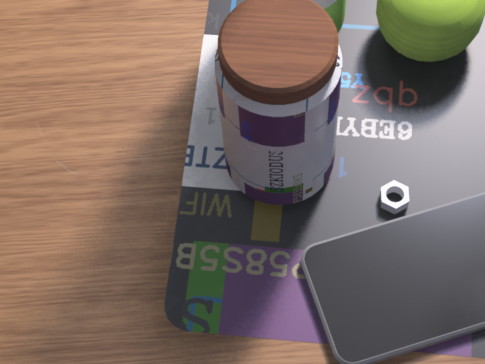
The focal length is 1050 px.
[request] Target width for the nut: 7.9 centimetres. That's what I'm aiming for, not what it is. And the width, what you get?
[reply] 1.7 centimetres.
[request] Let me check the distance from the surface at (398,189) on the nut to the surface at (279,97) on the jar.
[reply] 13.8 centimetres.
